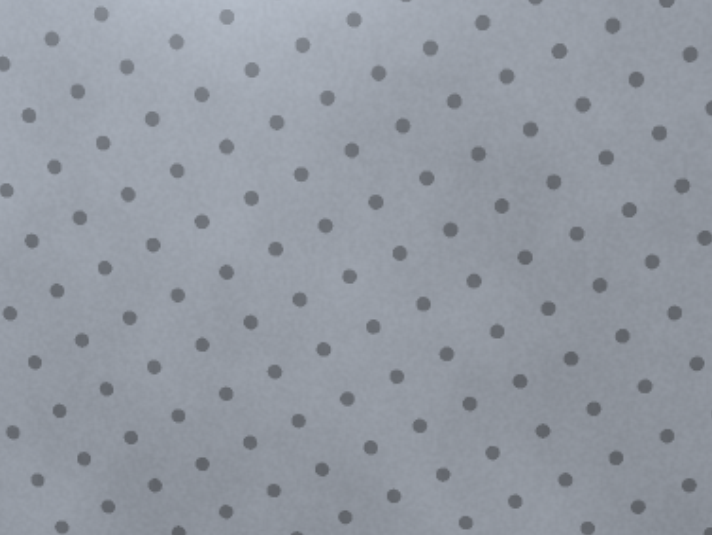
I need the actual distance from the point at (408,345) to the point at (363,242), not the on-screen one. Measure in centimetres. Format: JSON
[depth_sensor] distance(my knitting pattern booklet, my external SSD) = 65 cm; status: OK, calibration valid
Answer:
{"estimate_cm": 1.7}
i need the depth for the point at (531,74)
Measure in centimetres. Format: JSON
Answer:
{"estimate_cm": 10.4}
